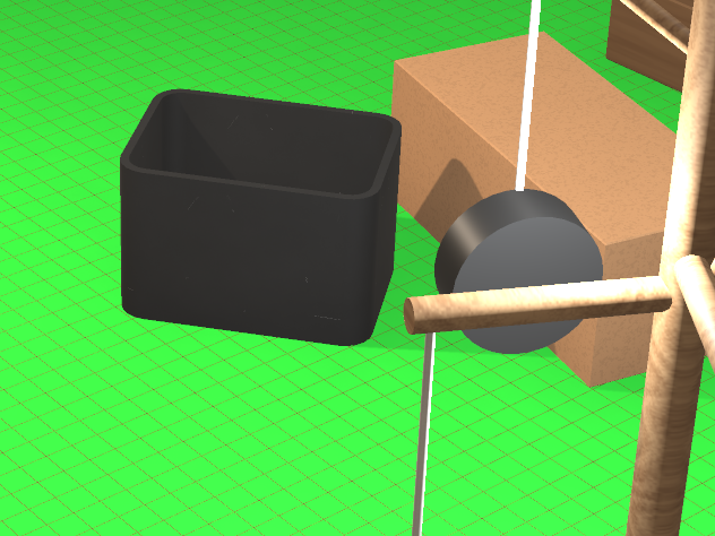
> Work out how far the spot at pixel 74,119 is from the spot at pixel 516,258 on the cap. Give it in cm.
approximately 61.1 centimeters
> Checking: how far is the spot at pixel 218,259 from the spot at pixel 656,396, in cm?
approximately 43.1 centimeters
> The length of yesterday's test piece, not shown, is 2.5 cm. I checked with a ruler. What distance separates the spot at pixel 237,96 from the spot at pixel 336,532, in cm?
approximately 28.4 centimeters
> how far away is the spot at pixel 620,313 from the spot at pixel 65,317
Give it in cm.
approximately 50.3 centimeters
